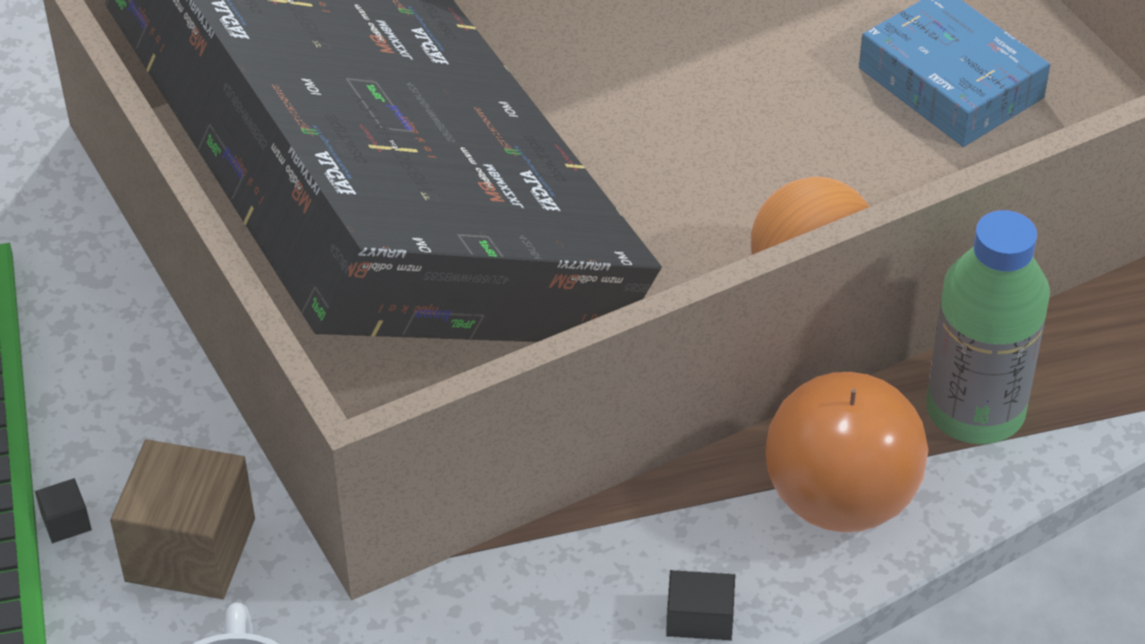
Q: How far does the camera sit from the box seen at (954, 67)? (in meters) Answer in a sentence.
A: The depth is 1.48 m.
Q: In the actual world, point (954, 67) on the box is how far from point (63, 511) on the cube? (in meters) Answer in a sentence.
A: It comes to 0.58 m.
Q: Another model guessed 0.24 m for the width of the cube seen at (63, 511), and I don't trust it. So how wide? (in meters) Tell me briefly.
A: The cube seen at (63, 511): about 0.02 m.
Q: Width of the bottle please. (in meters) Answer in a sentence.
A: That'd be about 0.05 m.
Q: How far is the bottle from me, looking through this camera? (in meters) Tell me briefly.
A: Close to 1.26 m.
